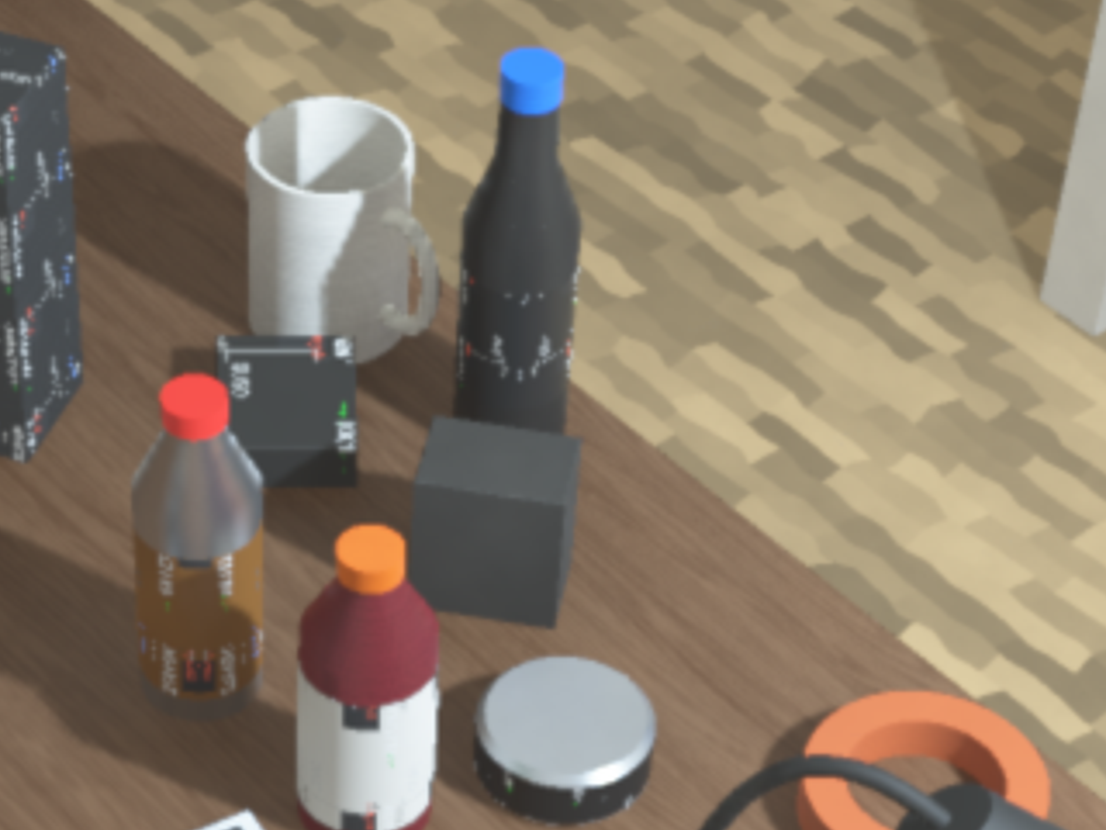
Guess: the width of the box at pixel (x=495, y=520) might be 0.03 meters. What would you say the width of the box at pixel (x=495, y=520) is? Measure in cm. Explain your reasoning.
Distance from the camera ≈ 161.1 cm
Endpoints: (414, 510), (571, 534)
Size in the image = sqrt((571 - 414)^2 + (534 - 510)^2) = 159 px
Focal length ≈ 3320 px
Physical size = distance from the camera * size in the image / focal length = 161.1 * 159 / 3320 = 7.7 cm
